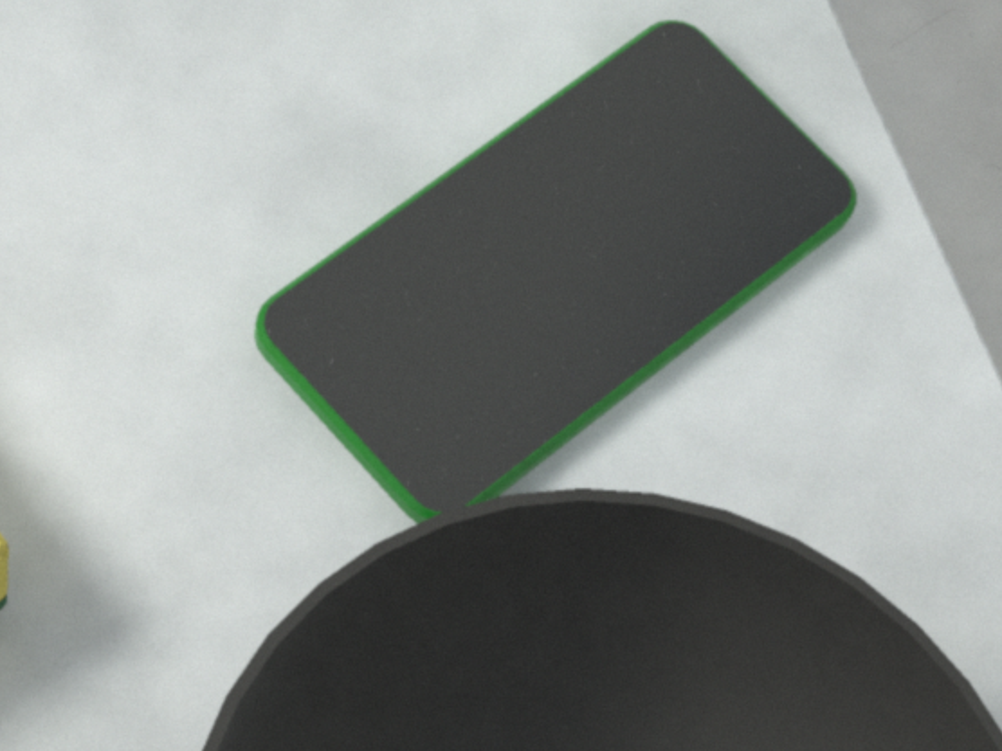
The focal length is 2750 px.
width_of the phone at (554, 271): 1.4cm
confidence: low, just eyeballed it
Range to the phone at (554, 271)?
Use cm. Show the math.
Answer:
Actual size ≈ 7.7 cm
Opposite edges: (469, 155), (645, 381)
Apparent size = √((645 − 469)² + (381 − 155)²) = 286 px
Depth = focal length × actual size / apparent size = 2750 × 7.7 / 286 = 74.0 cm
